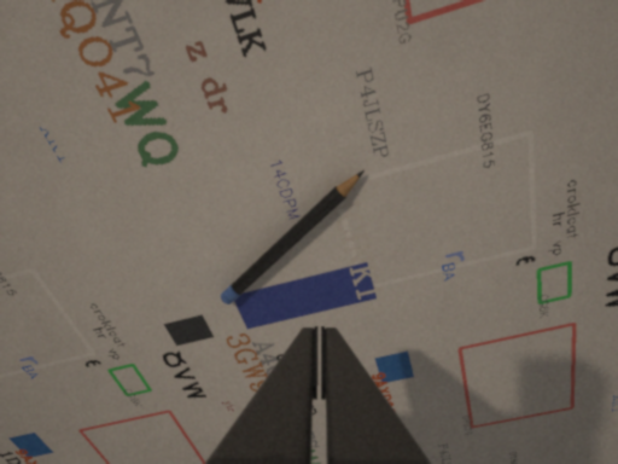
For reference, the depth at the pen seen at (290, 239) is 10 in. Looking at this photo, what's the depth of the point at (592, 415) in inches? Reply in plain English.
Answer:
Depth: 13.8 in.
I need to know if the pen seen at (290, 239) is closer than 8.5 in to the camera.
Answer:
No
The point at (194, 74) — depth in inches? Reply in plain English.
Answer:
That's 8.5 in.
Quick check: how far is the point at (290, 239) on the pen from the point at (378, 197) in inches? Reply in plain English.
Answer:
It comes to 2.4 in.
